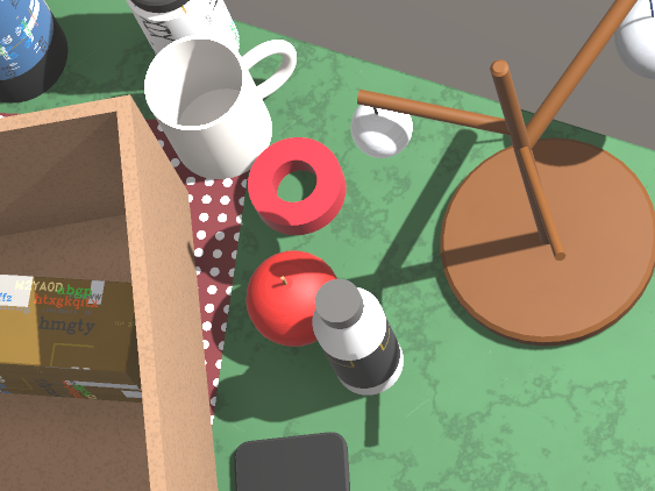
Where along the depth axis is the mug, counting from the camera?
Depth: 6.5 feet.
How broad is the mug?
Something like 0.3 feet.
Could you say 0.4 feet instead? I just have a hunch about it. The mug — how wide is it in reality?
About 0.3 feet across.
